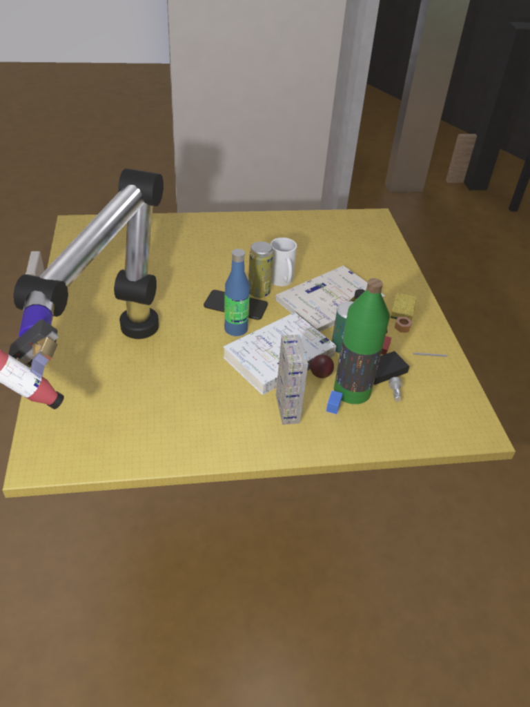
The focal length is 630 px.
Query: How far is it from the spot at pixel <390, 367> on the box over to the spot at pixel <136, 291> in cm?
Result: 63 centimetres
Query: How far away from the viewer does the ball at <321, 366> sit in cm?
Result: 146 centimetres
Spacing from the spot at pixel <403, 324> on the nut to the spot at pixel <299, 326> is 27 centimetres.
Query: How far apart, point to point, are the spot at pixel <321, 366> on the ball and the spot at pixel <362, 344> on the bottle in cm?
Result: 16 centimetres
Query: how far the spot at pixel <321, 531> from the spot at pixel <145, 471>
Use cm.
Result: 104 centimetres
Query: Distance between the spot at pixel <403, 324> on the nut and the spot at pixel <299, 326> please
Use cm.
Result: 27 centimetres
